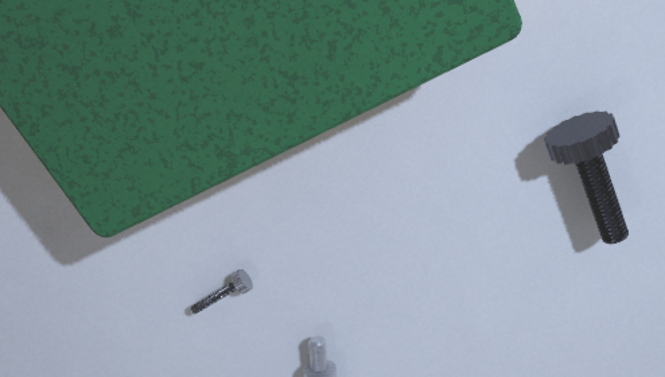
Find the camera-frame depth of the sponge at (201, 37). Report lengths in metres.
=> 0.171 m or so.
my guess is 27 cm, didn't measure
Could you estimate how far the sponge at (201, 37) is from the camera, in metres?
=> It's about 0.171 m away.
